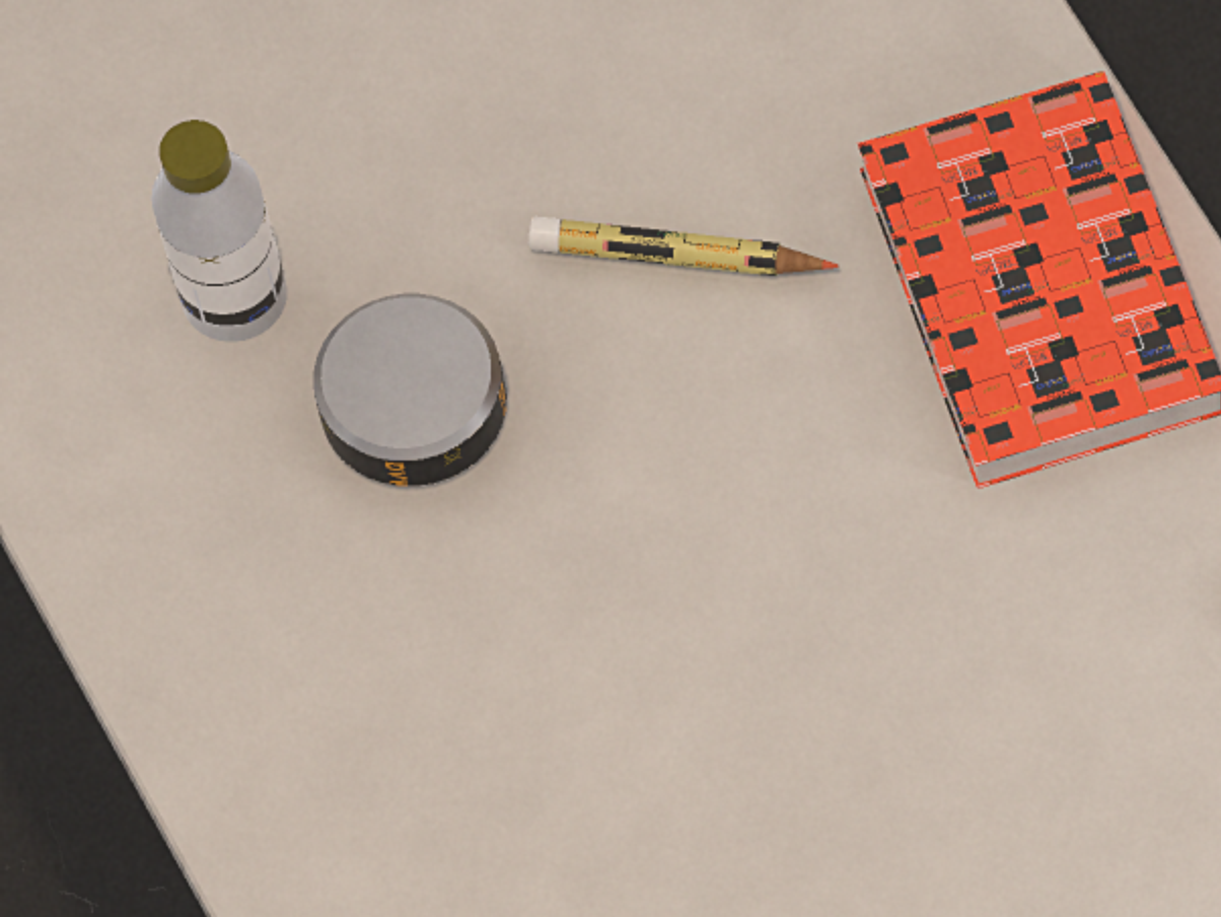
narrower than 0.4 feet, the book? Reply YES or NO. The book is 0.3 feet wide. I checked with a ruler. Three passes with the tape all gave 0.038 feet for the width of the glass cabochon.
YES
